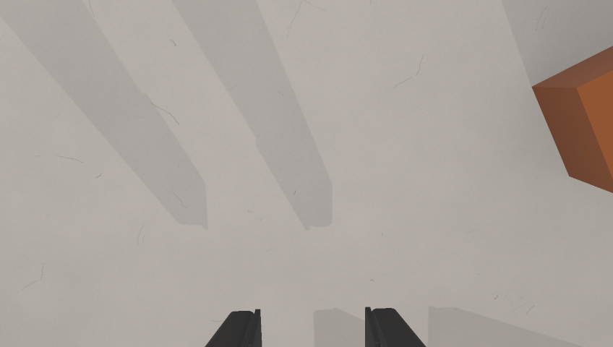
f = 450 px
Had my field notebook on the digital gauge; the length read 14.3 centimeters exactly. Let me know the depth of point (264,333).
16.6 centimeters.
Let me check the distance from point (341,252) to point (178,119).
7.3 centimeters.
